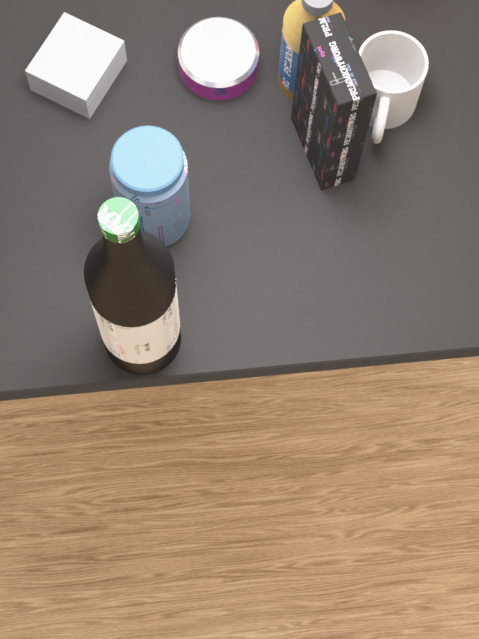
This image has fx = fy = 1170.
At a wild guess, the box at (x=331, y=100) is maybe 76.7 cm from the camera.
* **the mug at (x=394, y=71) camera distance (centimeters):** 124.9
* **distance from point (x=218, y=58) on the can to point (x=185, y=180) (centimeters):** 19.6
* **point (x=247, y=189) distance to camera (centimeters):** 120.7
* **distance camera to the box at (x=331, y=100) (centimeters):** 105.1
